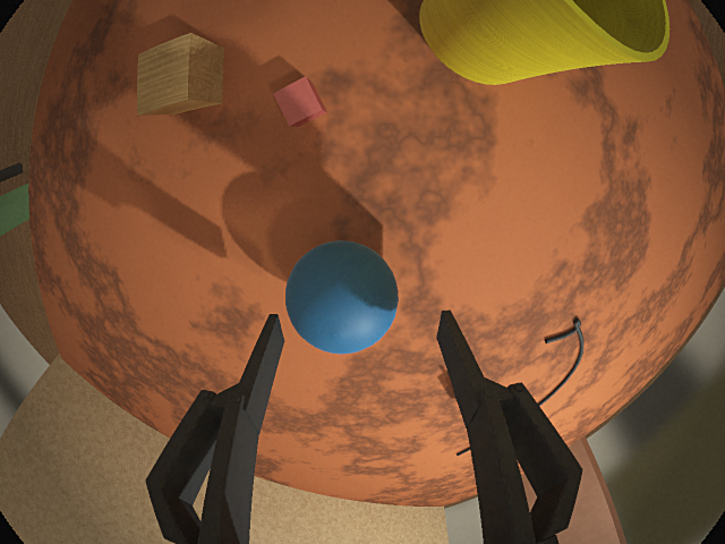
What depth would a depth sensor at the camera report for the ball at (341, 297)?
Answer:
5 in
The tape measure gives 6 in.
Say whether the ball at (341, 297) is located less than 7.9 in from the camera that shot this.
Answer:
yep
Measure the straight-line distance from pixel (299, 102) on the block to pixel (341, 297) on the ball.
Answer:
4.8 in
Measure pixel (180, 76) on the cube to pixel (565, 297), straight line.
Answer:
15.6 in
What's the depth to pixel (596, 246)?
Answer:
8.3 in
